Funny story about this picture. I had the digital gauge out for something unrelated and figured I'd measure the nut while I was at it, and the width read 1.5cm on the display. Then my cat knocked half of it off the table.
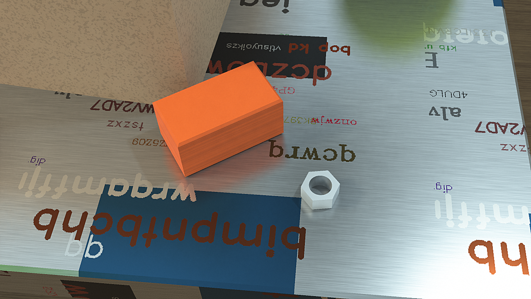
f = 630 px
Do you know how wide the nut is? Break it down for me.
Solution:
Real size = 1.5 cm (your figure)
There's nothing to calculate: the width is 1.5 cm.
